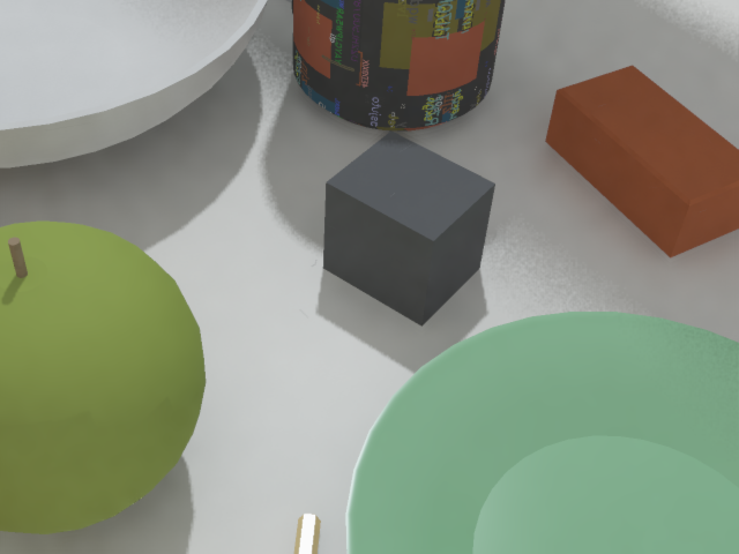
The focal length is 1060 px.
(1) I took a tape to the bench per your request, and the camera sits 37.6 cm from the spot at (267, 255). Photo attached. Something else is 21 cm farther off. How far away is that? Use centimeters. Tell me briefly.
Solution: It works out to 58.6 cm.
